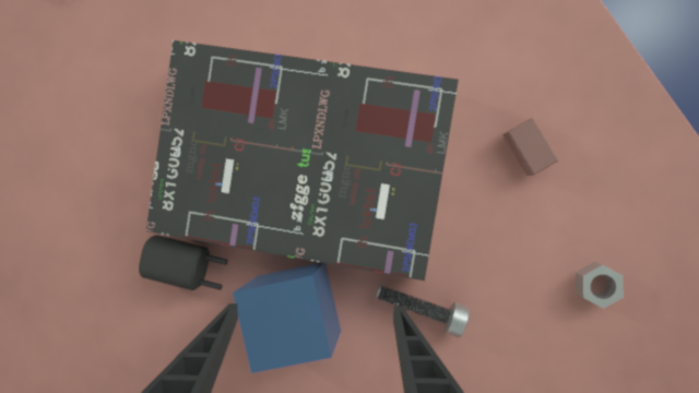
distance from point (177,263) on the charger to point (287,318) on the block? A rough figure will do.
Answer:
9 centimeters
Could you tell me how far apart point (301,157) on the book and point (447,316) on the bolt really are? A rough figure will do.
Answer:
15 centimeters
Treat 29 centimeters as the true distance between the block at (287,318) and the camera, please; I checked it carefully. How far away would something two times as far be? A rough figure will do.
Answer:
58 centimeters
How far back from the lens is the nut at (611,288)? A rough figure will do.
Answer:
31 centimeters
